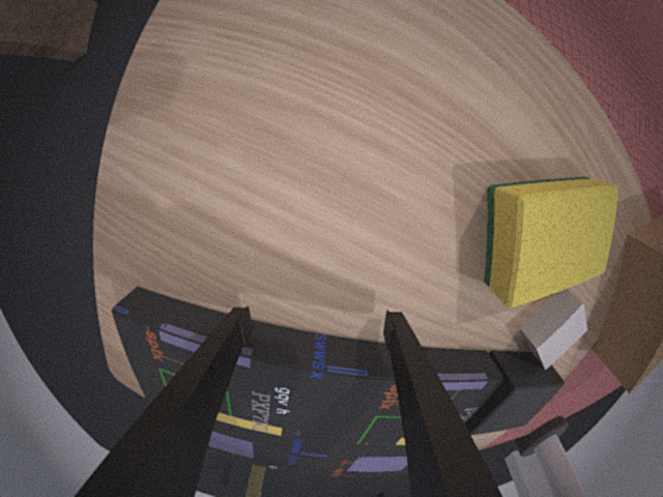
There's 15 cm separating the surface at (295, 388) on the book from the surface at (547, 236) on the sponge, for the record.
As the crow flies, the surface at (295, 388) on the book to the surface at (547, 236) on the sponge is 15 cm.
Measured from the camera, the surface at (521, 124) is 10 cm away.
